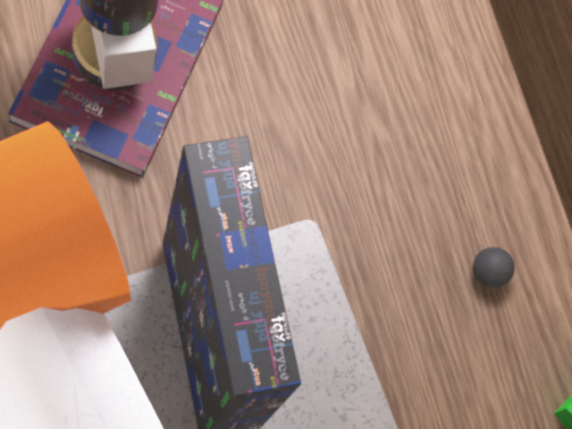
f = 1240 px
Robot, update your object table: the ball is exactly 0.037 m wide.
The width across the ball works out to 0.037 m.
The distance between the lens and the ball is 1.126 m.
